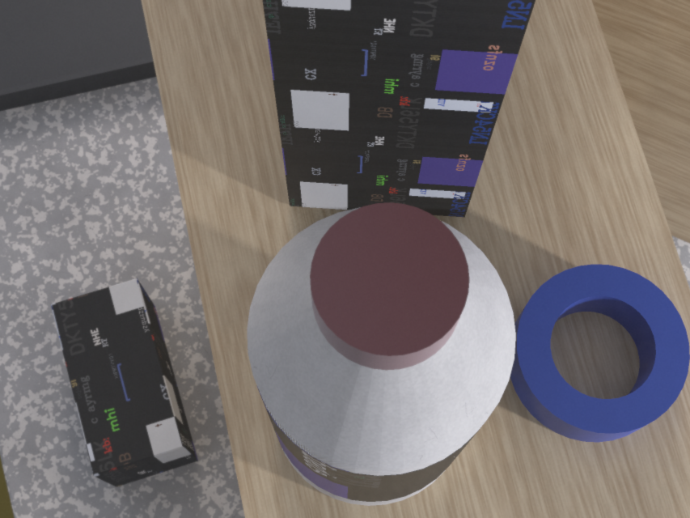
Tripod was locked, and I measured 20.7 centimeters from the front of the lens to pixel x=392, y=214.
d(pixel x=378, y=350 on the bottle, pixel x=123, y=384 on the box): 53.2 centimeters
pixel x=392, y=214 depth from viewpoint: 20.7 centimeters
